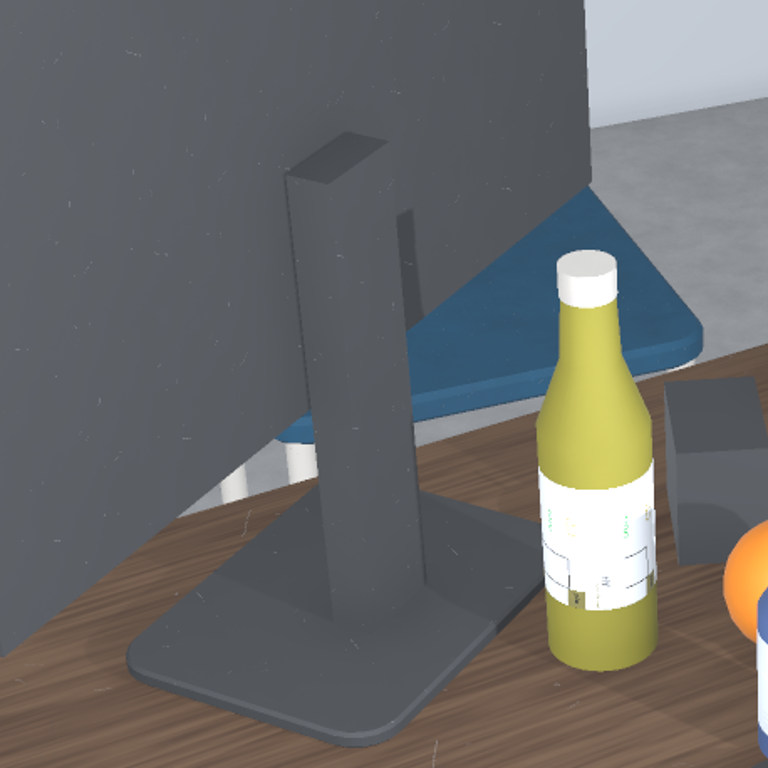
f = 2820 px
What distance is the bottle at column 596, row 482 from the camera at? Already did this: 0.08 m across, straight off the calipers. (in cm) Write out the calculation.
True size = 8.0 cm (as stated)
Endpoints: (539, 462), (651, 458)
Size in pixels = √((651 − 539)² + (462 − 458)²) = 112 px
Depth = focal length × true size ÷ size in pixels = 2820 × 8.0 ÷ 112 = 201.4 cm
